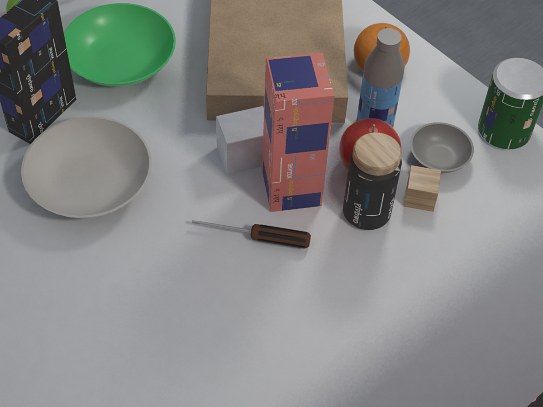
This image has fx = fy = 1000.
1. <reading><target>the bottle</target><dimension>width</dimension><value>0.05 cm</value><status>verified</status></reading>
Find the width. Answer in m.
That 0.05 cm doesn't fit this picture. I'd estimate 0.05 m.
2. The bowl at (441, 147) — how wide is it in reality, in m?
0.08 m
